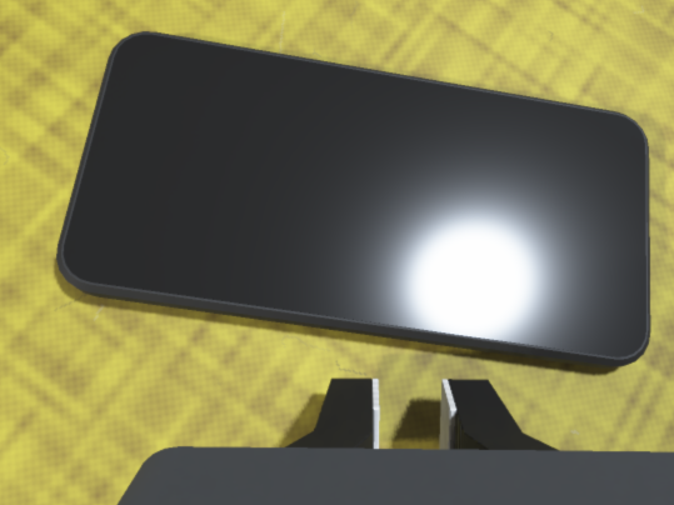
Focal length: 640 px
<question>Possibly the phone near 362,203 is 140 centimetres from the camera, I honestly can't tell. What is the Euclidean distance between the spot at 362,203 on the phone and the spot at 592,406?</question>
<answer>About 7.5 centimetres.</answer>
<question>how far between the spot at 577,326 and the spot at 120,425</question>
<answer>About 10.7 centimetres.</answer>
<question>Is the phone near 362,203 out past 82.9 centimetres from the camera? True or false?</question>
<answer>False.</answer>
